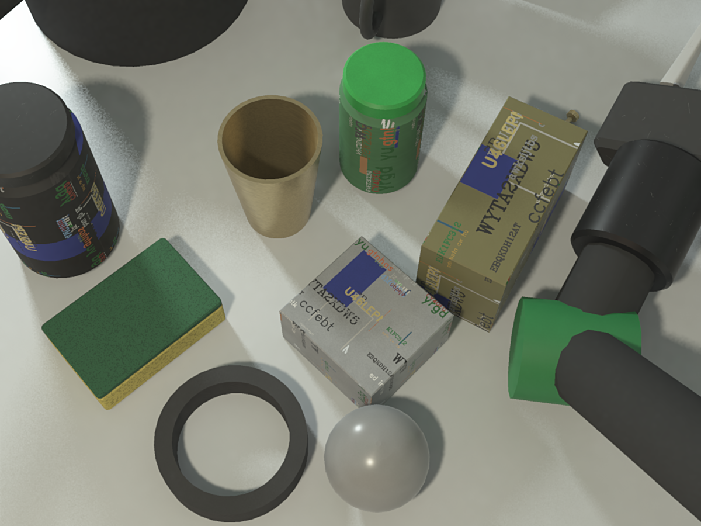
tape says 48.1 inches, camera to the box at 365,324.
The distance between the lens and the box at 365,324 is 48.1 inches.
